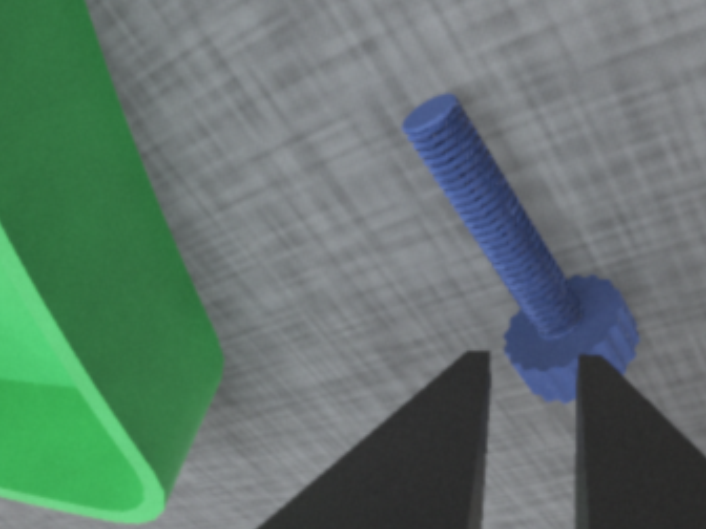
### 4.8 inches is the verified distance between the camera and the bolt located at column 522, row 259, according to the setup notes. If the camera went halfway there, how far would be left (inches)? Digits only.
2.4

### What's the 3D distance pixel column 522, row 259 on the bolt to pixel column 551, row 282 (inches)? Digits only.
0.3

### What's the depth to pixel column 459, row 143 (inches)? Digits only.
4.4

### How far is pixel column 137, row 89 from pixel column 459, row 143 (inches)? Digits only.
2.6

